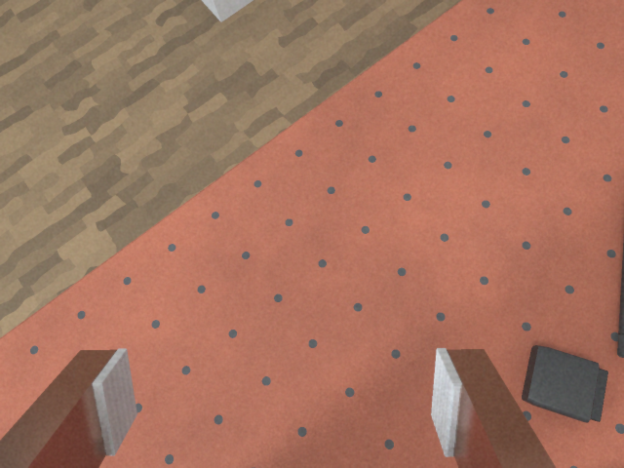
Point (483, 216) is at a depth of 0.29 metres.
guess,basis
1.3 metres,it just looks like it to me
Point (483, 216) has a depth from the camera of 0.29 metres.
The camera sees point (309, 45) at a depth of 1.11 metres.
